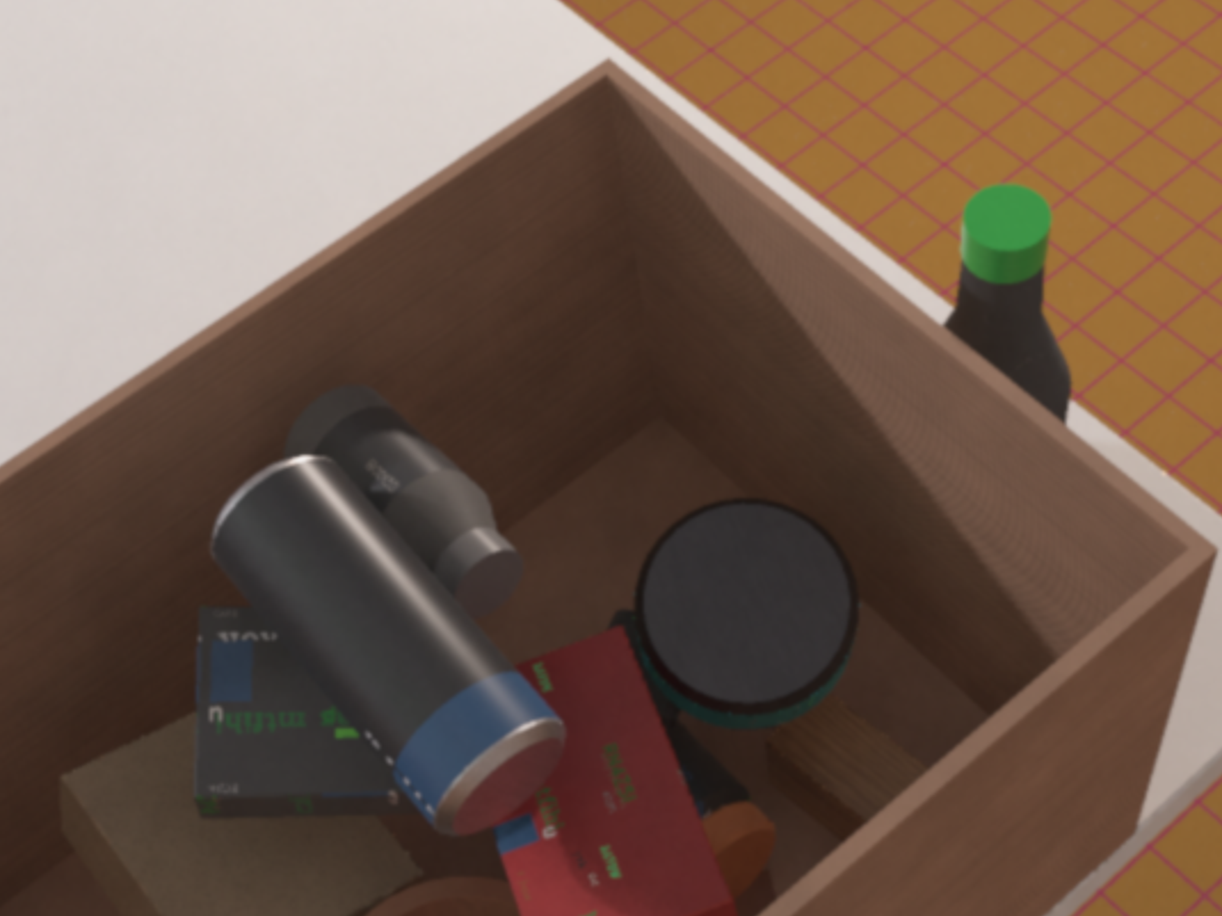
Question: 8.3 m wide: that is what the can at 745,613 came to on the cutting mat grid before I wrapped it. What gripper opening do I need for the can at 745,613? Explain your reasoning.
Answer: 8.3 m can't be right, so I'll go by the picture.
Distance ≈ 72.6 cm
Opposite edges: (636, 614), (857, 614)
Apparent size = 857 - 636 = 221 px
Focal length ≈ 1940 px
Actual size = distance · apparent size / focal length = 72.6 · 221 / 1940 = 8.3 cm
